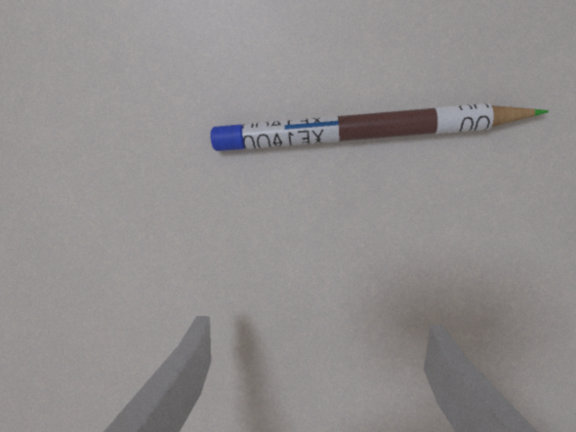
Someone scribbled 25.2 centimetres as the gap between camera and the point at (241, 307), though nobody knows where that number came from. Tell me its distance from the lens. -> 20.4 centimetres.
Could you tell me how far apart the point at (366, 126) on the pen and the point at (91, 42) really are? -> 11.9 centimetres.
